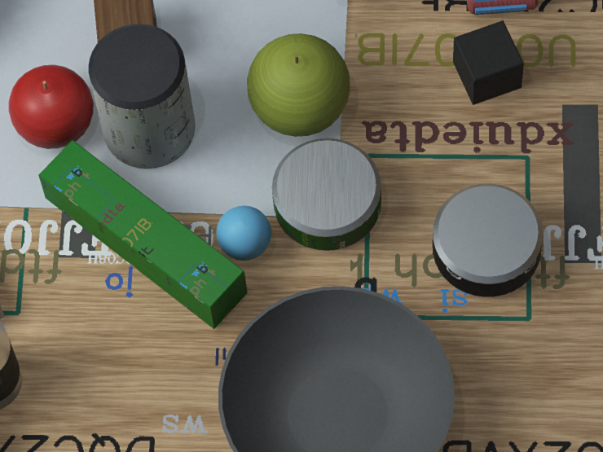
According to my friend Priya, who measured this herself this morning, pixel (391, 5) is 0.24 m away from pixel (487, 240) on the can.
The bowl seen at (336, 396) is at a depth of 1.89 m.
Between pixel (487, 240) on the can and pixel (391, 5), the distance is 0.24 m.
